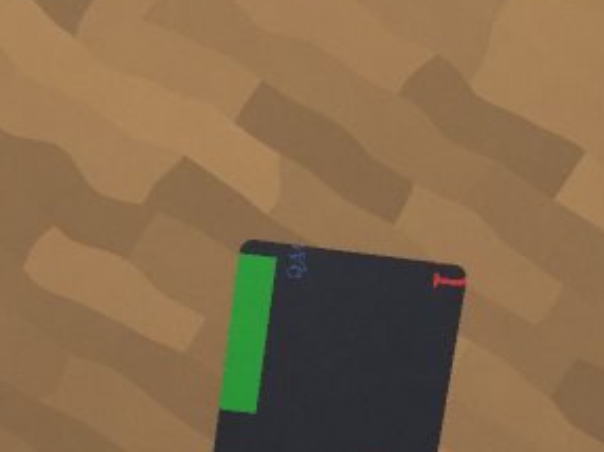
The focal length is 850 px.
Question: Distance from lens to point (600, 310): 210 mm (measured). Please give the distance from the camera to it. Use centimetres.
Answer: Based on your figure, 21 cm.

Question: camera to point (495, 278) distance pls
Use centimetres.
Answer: 20.7 cm from the camera.

